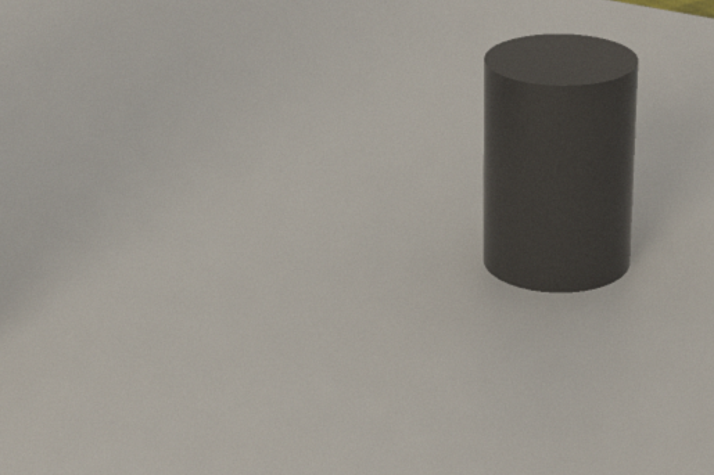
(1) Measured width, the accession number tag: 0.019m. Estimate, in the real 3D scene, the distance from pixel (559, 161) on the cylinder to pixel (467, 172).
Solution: ~0.05m
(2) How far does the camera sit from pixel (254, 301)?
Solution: ~0.261m
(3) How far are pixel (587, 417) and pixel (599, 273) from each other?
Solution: ~0.036m
